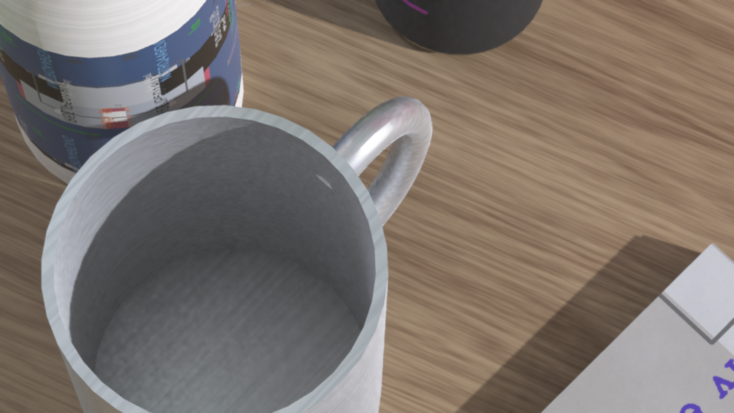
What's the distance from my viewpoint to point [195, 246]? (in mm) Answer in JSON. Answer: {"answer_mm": 729}
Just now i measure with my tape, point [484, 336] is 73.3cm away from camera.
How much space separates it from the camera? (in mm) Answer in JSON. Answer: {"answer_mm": 733}
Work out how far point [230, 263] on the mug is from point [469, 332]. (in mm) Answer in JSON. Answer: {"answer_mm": 71}
